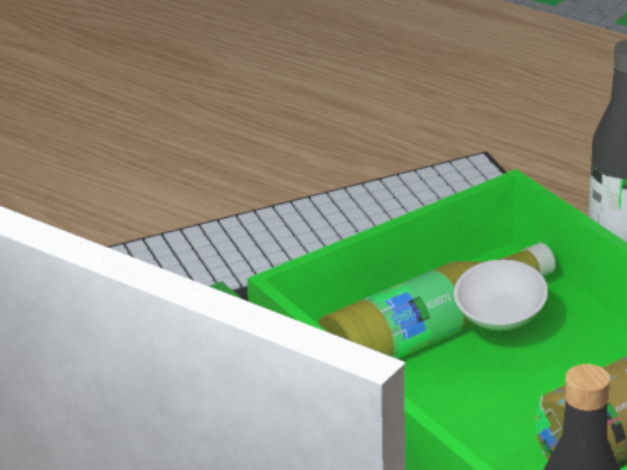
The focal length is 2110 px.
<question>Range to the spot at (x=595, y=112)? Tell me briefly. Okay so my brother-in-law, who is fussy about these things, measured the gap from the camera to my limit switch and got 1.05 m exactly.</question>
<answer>2.21 m from the camera.</answer>
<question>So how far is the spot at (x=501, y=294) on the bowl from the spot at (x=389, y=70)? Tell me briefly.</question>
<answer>approx 0.51 m</answer>
